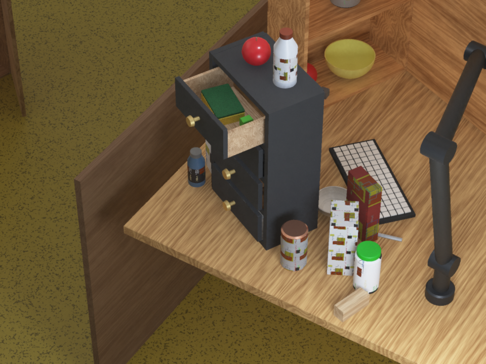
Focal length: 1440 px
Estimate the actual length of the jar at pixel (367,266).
13 cm
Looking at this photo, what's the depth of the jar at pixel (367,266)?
342 cm
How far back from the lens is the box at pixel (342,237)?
345 cm
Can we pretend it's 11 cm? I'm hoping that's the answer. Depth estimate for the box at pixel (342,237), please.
345 cm
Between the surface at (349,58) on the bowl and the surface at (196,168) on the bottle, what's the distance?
67 cm
